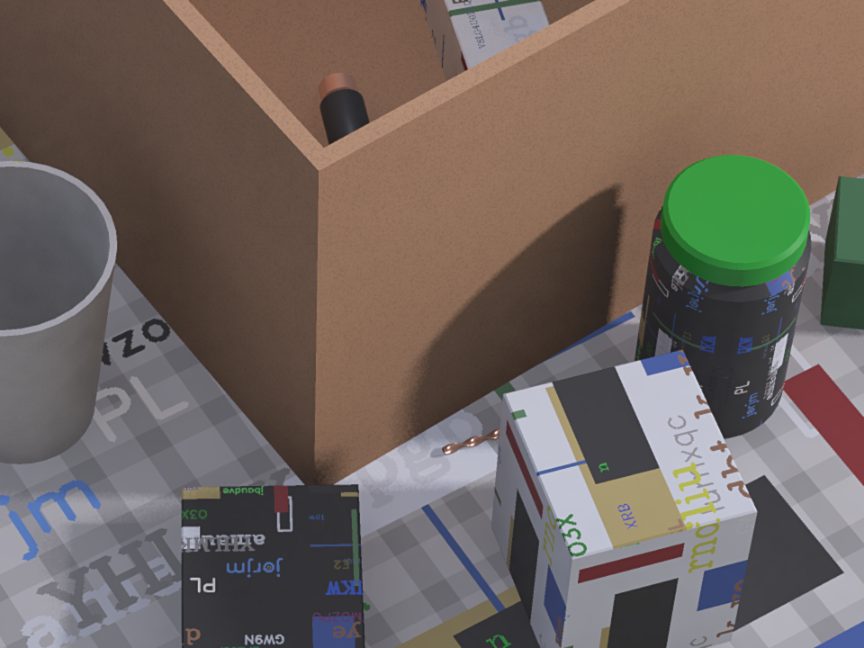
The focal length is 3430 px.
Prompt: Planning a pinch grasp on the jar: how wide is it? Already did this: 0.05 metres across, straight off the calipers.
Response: 0.05 metres.

